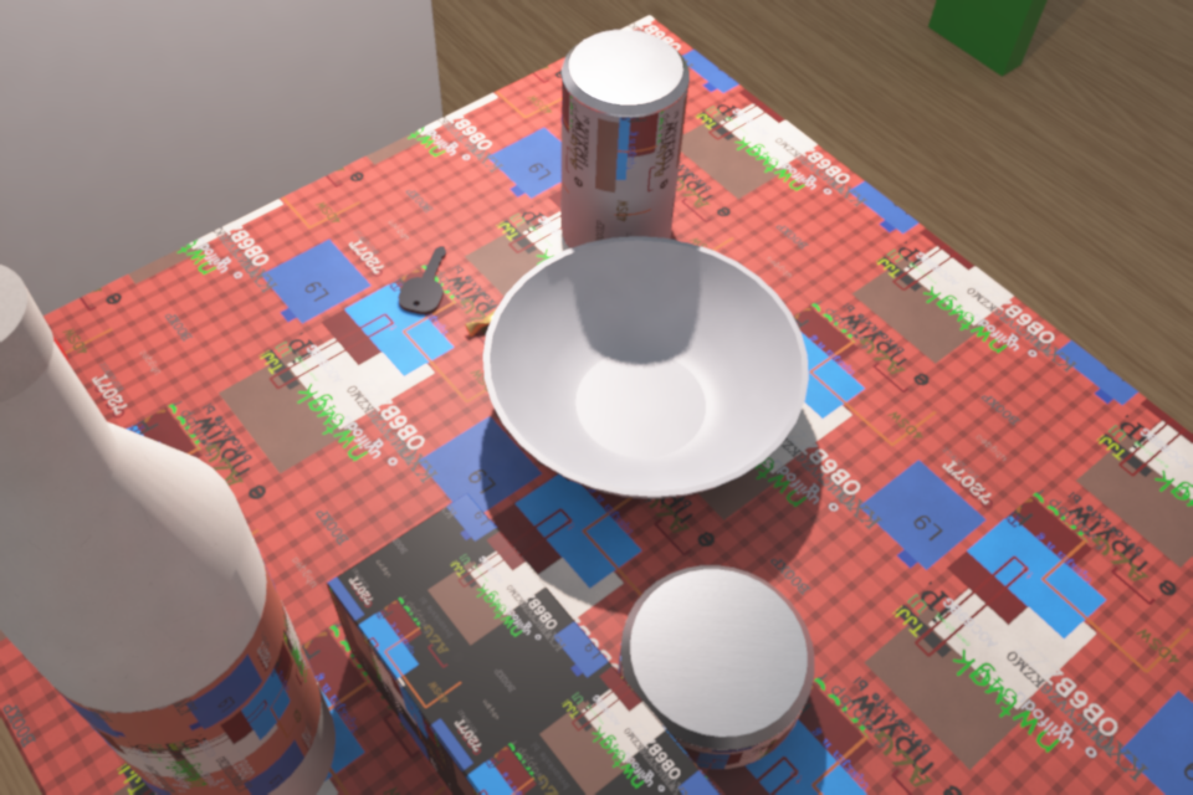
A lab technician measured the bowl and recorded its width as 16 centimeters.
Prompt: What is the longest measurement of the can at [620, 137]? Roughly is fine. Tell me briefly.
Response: 11 centimeters.

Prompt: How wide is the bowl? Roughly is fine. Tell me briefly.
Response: 16 centimeters, going by the figure you gave.

